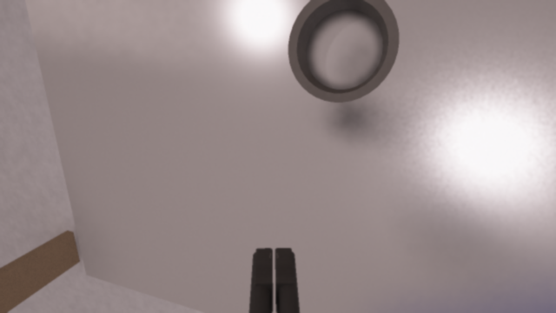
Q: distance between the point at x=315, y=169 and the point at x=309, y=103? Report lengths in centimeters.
8 centimeters

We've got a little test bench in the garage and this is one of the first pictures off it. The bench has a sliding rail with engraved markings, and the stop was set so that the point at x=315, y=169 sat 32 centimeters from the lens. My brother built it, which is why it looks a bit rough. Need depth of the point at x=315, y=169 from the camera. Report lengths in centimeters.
32 centimeters

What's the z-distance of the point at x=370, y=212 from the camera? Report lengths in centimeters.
32 centimeters

